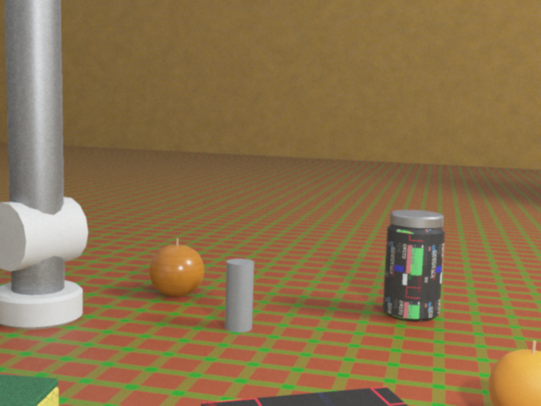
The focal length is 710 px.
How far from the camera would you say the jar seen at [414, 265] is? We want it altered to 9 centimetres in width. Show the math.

Actual size ≈ 6.9 cm
Edge pixels: (385, 264), (442, 267)
Size in pixels = √((442 − 385)² + (267 − 264)²) = 57 px
Distance = focal length × actual size ÷ size in pixels = 710 × 6.9 ÷ 57 = 85.9 cm
